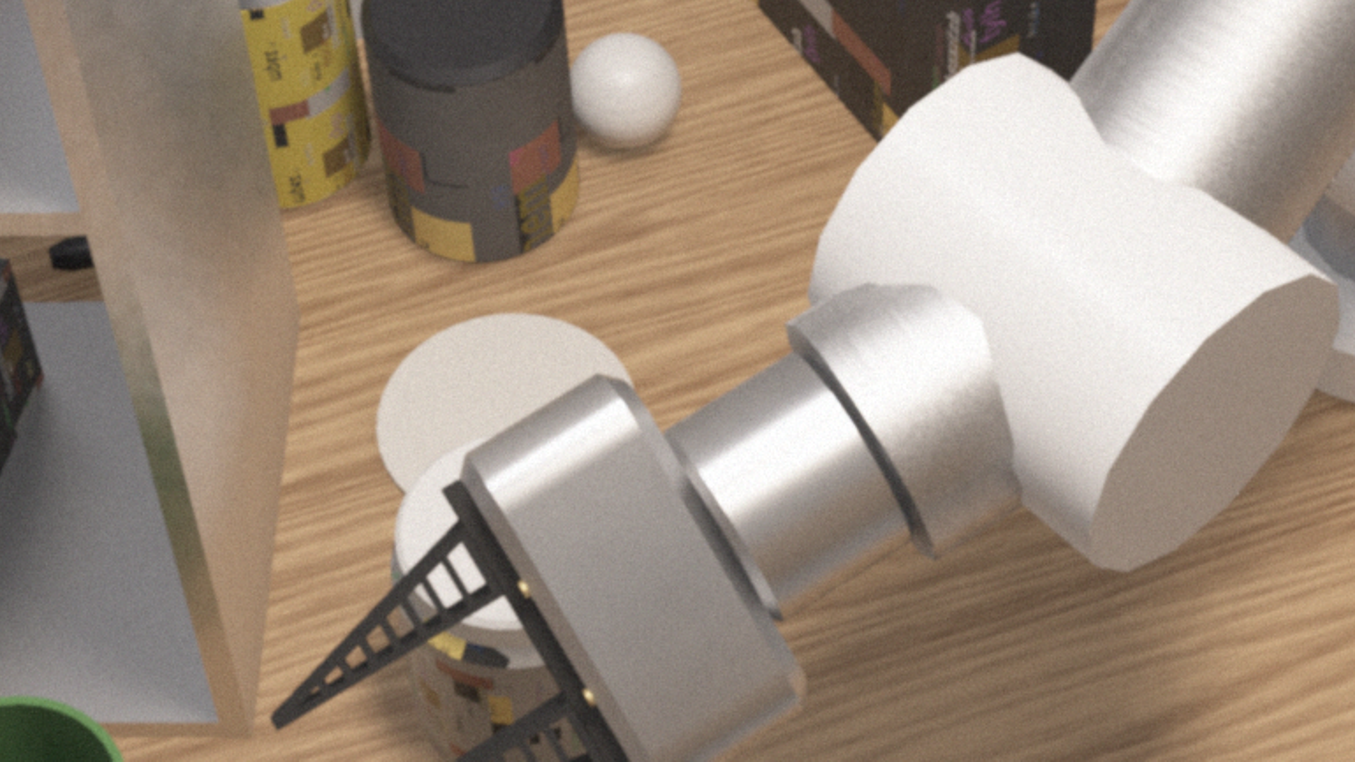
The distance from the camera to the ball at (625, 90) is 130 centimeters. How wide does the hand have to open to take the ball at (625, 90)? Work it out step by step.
Distance from the camera ≈ 130.0 cm, as given
Edge pixels: (572, 90), (680, 90)
Size in the image = 680 − 572 = 108 px
Focal length ≈ 3360 px
Real size = distance from the camera × size in the image / focal length = 130.0 × 108 / 3360 = 4.2 cm
